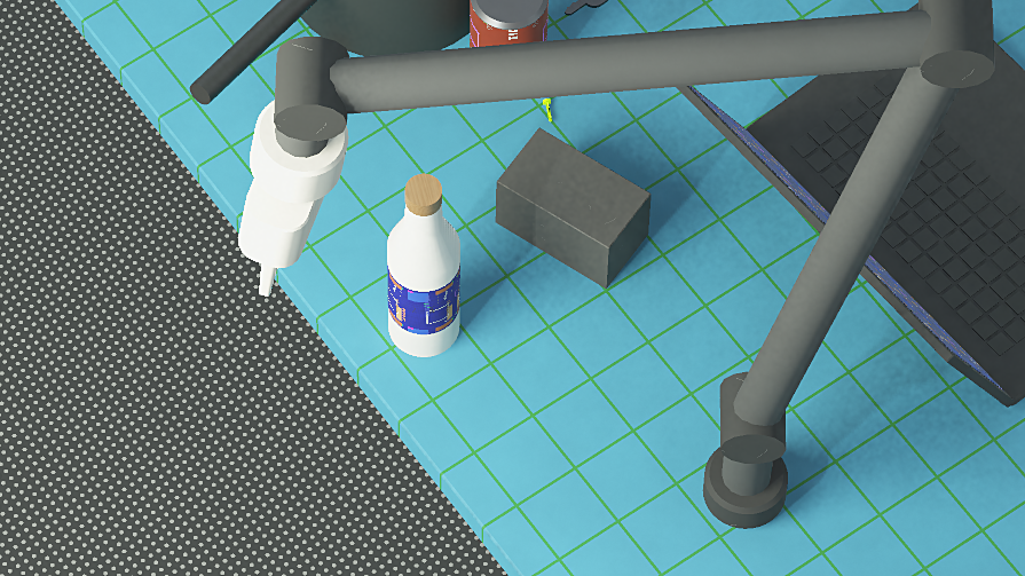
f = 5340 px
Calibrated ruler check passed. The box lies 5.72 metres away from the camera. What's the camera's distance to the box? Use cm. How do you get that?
Depth ≈ 572.0 cm (as stated)
So the depth is 572.0 cm.
